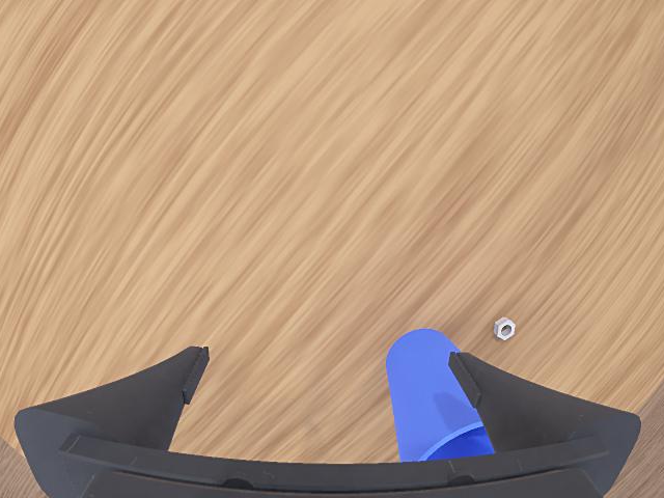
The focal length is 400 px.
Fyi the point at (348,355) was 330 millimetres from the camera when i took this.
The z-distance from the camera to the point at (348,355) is 330 millimetres.
